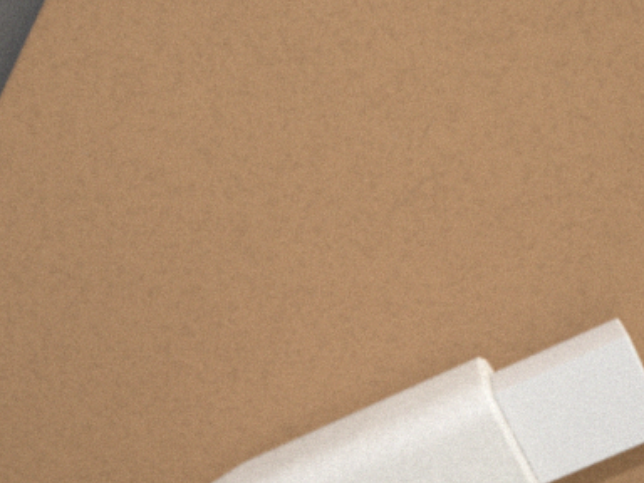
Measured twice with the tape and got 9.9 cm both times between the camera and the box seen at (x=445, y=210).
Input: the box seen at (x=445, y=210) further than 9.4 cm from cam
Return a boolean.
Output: True
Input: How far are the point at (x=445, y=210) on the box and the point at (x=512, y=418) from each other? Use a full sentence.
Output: The distance from the point at (x=445, y=210) on the box to the point at (x=512, y=418) is 2.5 cm.
